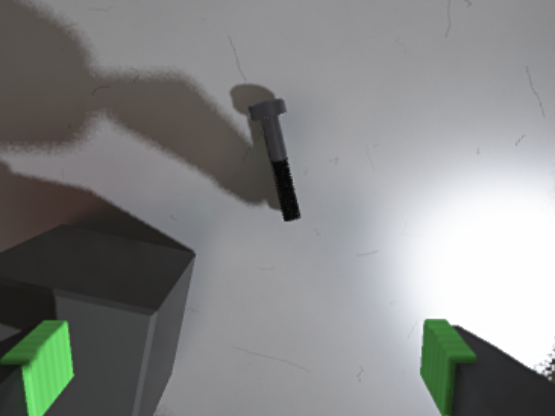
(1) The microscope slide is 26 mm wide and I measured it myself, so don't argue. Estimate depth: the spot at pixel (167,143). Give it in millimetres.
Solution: 174 mm
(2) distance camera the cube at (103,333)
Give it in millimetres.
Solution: 128 mm
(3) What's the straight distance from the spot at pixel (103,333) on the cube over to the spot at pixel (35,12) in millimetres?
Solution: 129 mm
